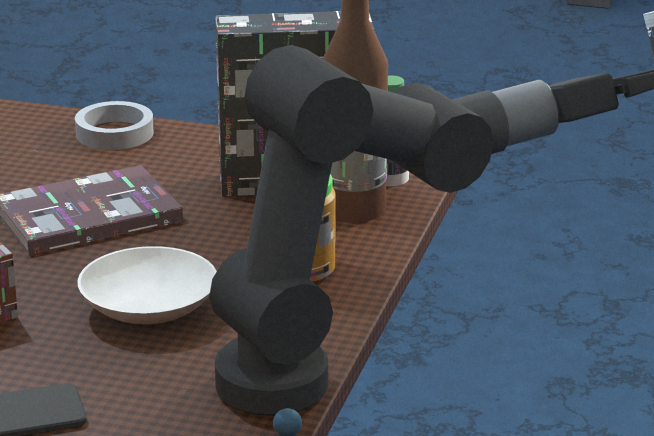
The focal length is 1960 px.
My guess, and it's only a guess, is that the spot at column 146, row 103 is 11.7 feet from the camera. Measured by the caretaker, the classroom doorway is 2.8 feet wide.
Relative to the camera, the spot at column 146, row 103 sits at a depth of 15.9 feet.
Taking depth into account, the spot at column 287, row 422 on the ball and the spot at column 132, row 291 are 1.1 feet apart.
